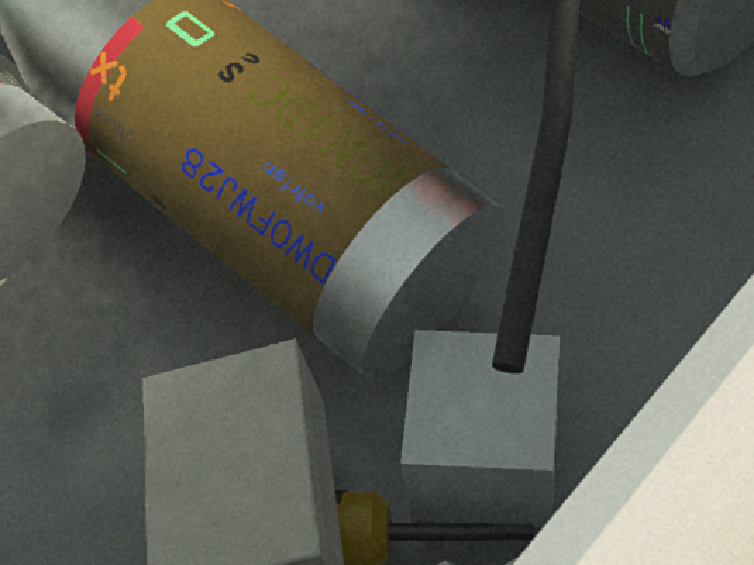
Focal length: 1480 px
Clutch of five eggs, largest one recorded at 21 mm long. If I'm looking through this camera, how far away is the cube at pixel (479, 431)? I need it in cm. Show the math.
Actual size ≈ 3.2 cm
Opposite edges: (405, 425), (555, 431)
Apparent size = √((555 − 405)² + (431 − 425)²) = 150 px
Depth = focal length × actual size / apparent size = 1480 × 3.2 / 150 = 31.6 cm
